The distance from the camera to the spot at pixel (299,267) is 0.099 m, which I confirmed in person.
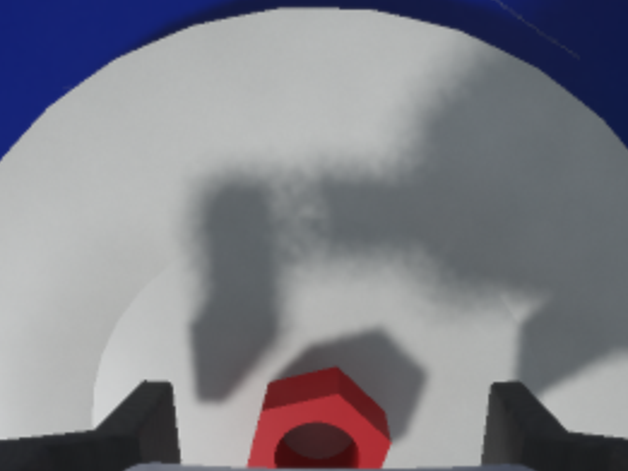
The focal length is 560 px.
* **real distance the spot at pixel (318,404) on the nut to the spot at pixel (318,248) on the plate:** 0.027 m
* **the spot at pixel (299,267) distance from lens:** 0.099 m
